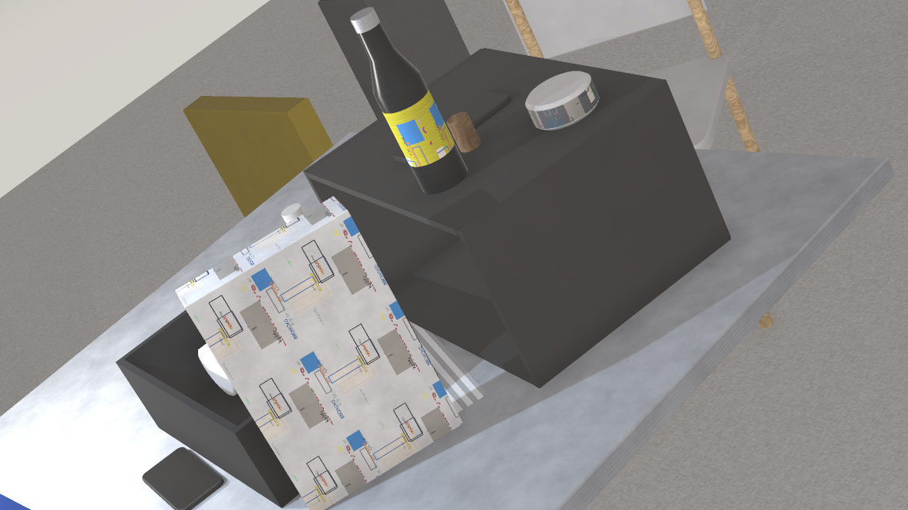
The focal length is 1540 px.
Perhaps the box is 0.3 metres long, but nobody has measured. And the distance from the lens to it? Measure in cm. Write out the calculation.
Real size ≈ 32.0 cm
Edge pixels: (256, 242), (391, 468)
Apparent size = √((391 - 256)² + (468 - 242)²) = 263 px
Distance from the camera = focal length · real size / apparent size = 1540 · 32.0 / 263 = 187.4 cm
